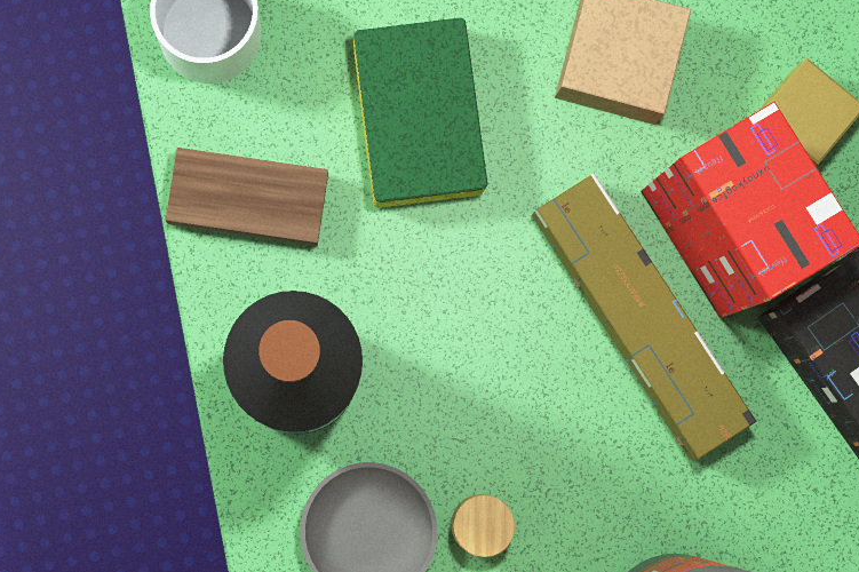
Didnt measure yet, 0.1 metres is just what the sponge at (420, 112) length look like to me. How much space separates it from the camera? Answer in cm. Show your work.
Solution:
Physical size: about 11.1 cm
Endpoints: (409, 24), (431, 200)
Apparent size = sqrt((431 - 409)^2 + (200 - 24)^2) = 177 px
Focal length: about 2230 px
Depth = focal length * physical size / apparent size = 2230 * 11.1 / 177 = 139.8 cm
